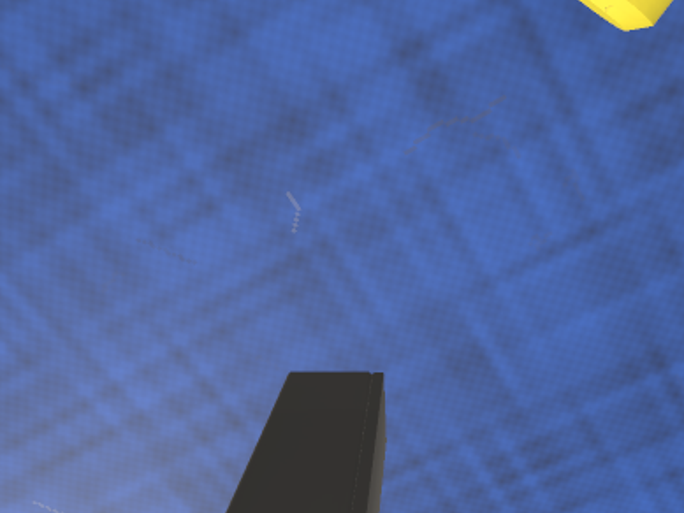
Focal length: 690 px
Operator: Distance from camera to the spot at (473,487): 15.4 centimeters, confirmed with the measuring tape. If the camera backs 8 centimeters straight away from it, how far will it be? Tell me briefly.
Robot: That would be 23.4 centimeters.
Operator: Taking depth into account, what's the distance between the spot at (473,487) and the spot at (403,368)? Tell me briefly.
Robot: Straight line: 3.6 centimeters.
